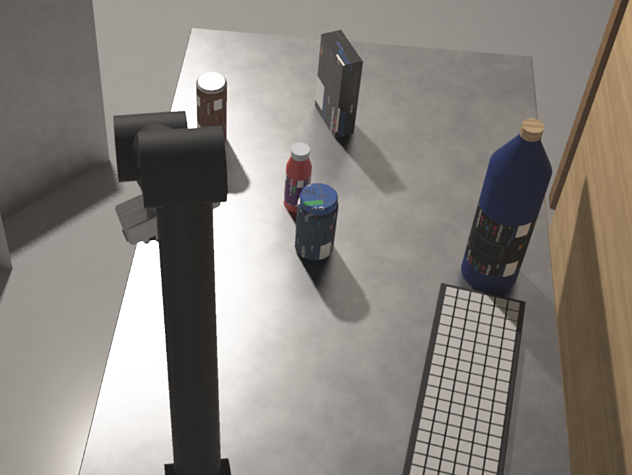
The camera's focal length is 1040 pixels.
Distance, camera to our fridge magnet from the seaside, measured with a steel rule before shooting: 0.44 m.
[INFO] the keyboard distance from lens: 1.47 m.
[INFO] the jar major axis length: 0.13 m.
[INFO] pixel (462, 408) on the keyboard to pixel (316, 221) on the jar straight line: 0.35 m.
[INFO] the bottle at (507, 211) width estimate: 0.09 m.
